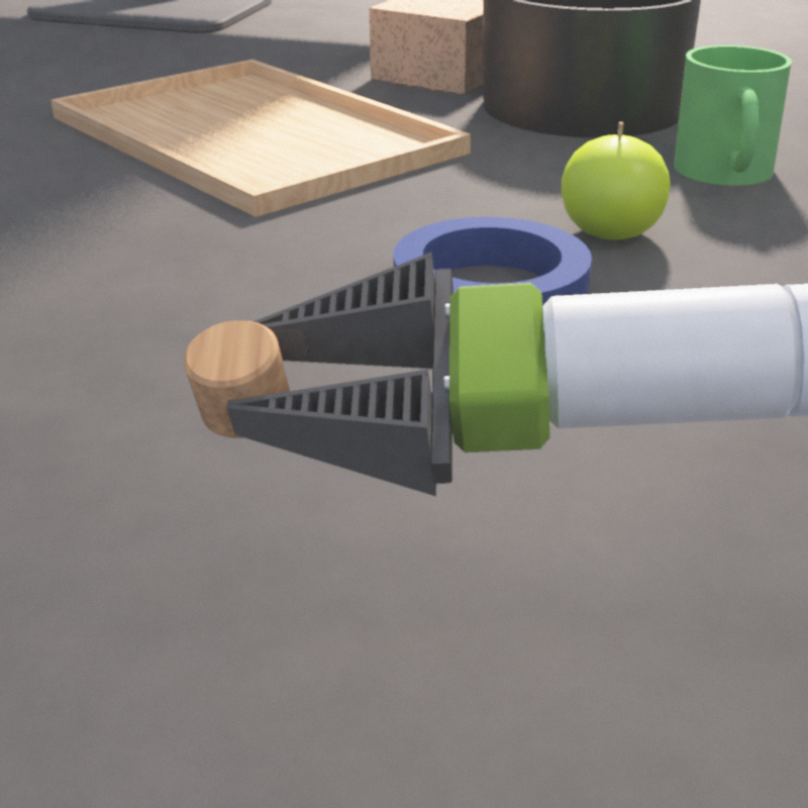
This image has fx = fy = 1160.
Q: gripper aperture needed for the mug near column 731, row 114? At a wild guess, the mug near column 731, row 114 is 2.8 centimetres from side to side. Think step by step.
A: Distance ≈ 78.4 cm
Opposite edges: (680, 109), (781, 121)
Span in the image = √((781 - 680)² + (121 - 109)²) = 102 px
Real span = distance × span in the image / focal length = 78.4 × 102 / 1160 = 6.9 cm
